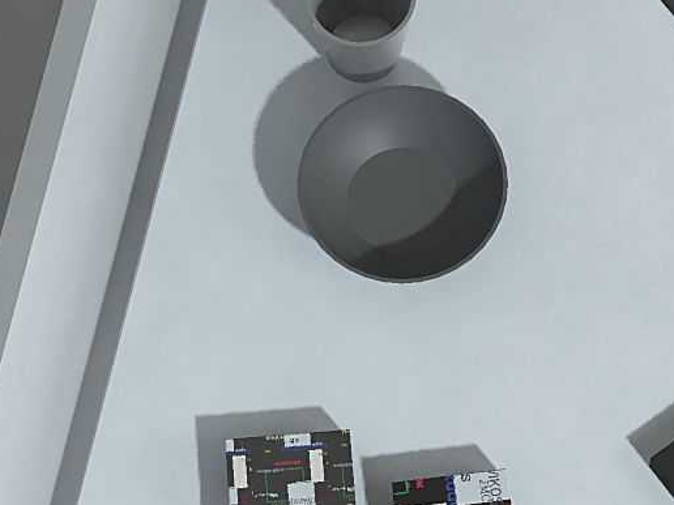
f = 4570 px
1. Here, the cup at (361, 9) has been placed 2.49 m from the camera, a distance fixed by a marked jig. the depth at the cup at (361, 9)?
2.49 m.
